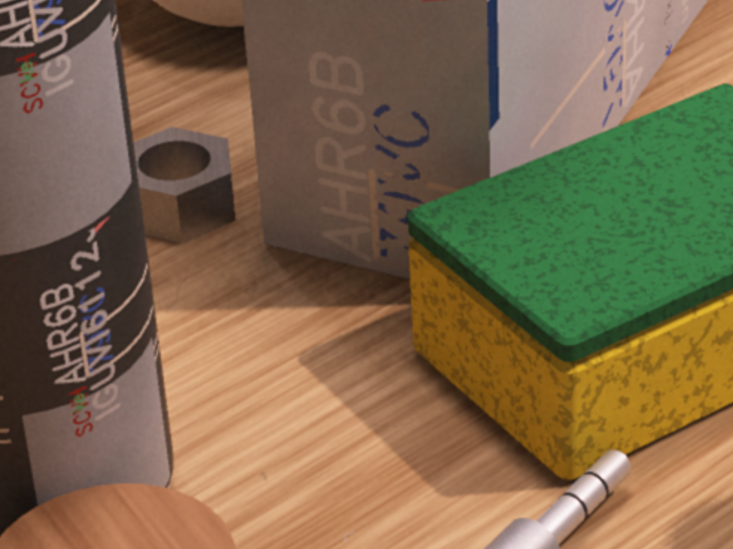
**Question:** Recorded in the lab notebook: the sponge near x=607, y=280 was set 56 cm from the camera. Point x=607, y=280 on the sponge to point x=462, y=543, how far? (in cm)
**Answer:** 7.2 cm.

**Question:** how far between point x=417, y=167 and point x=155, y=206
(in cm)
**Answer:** 8.3 cm.

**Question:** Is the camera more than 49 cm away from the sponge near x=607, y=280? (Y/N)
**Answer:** Y.

